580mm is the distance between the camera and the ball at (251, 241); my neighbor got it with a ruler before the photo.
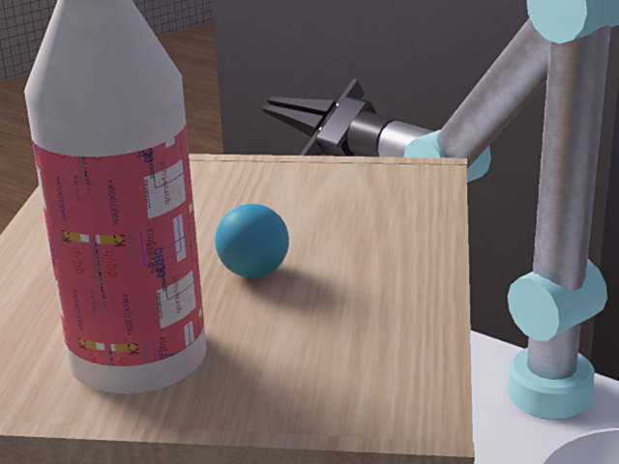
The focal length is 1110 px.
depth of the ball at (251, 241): 580mm
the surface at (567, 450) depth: 923mm
